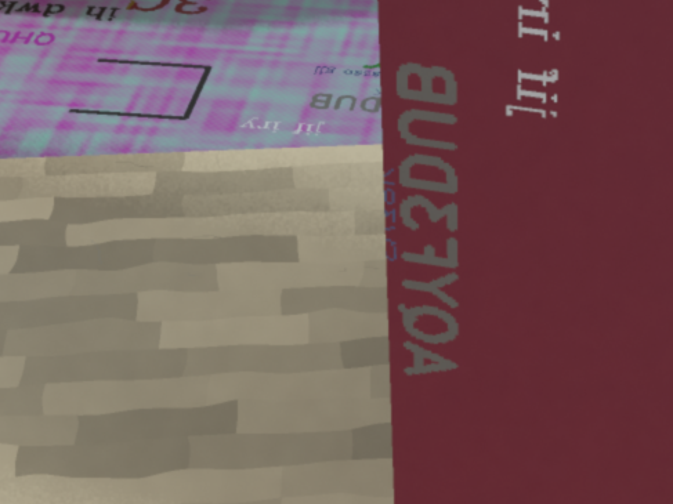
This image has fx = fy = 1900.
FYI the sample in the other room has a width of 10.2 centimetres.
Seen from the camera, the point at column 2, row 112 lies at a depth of 43.1 centimetres.
